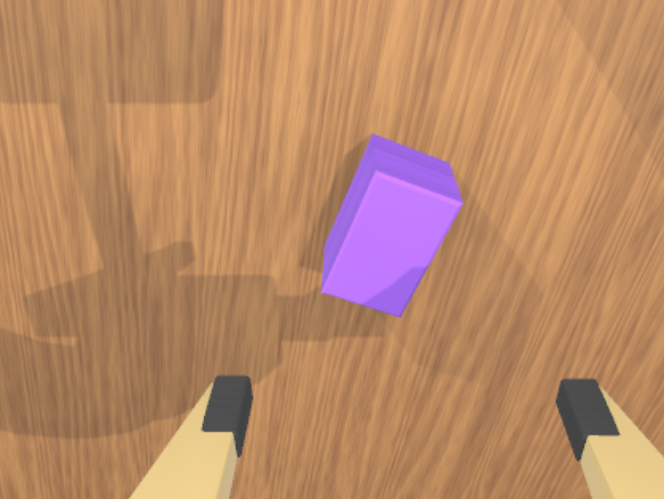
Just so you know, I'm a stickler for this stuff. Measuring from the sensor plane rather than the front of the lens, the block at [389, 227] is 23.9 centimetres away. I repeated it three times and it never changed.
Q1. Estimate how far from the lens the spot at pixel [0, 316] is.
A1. 31.9 centimetres from the camera.

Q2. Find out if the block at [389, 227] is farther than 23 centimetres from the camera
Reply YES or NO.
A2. YES

